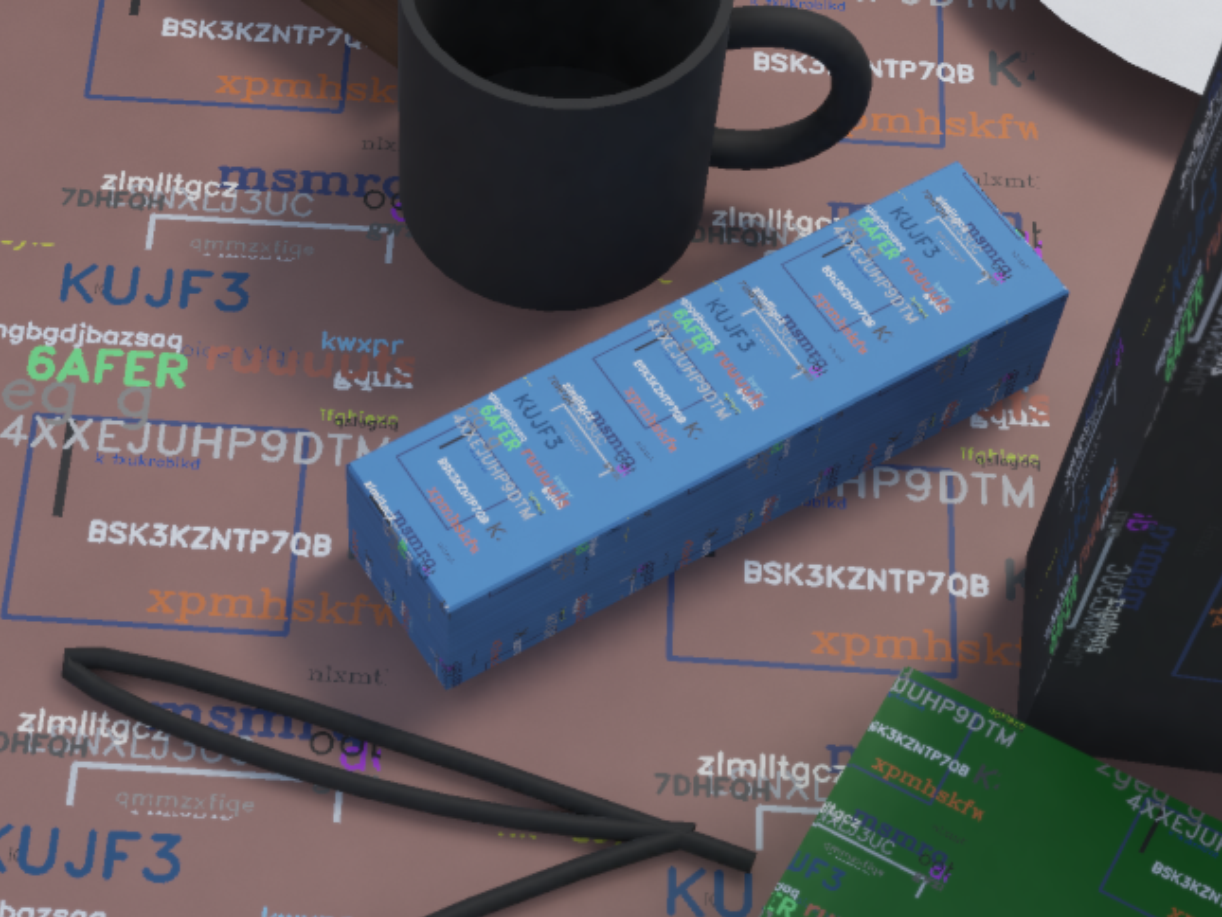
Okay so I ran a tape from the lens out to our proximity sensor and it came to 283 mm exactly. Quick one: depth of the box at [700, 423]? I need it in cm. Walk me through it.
Real size ≈ 17.6 cm
Endpoints: (378, 587), (1029, 246)
Apparent size = √((1029 − 378)² + (587 − 246)²) = 735 px
Focal length ≈ 2770 px
Depth = focal length × real size / apparent size = 2770 × 17.6 / 735 = 66.3 cm
